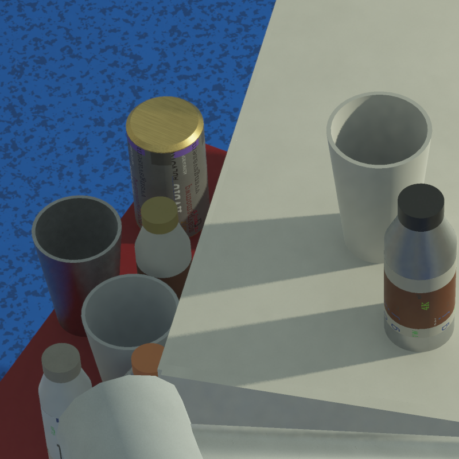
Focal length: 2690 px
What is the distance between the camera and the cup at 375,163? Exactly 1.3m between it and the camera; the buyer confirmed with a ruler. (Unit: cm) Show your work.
Distance from the camera ≈ 130.0 cm, as given
Answer: 130.0 cm
